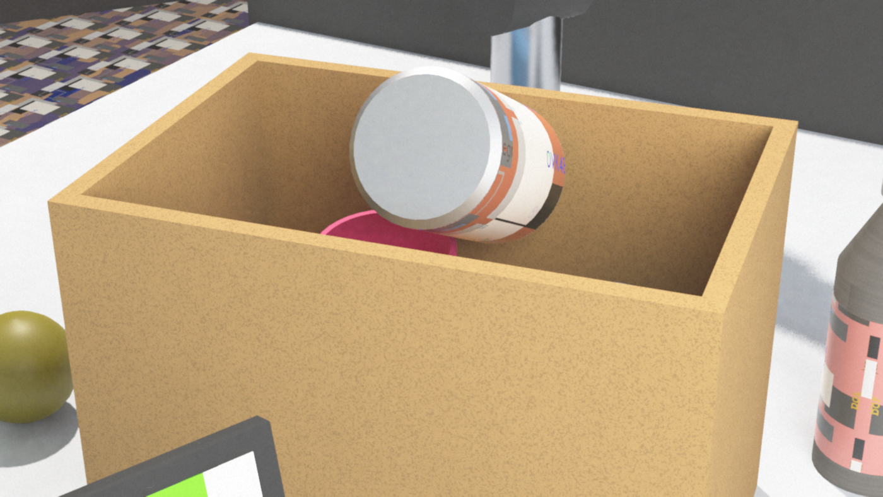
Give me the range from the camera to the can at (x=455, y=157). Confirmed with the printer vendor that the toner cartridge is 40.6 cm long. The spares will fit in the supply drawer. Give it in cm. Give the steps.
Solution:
True size ≈ 7.2 cm
Edge pixels: (422, 230), (492, 89)
Size in the image = √((492 - 422)² + (230 - 89)²) = 157 px
Focal length ≈ 1510 px
Distance from the camera = focal length × true size / size in the image = 1510 × 7.2 / 157 = 69.2 cm
